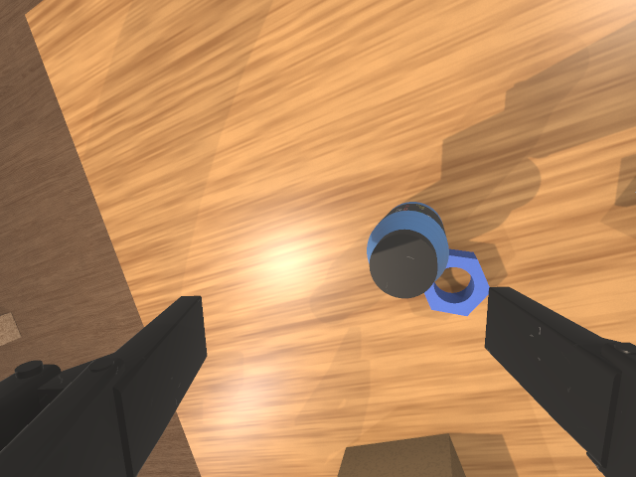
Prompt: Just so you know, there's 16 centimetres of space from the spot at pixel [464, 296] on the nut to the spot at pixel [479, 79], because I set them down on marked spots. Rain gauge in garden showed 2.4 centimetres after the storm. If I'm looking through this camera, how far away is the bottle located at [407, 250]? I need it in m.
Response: 0.178 meters.

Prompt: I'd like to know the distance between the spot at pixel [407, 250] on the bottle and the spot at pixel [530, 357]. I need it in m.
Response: 0.075 meters.

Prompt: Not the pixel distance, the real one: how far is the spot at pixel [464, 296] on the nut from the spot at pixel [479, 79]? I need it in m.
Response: 0.16 meters.

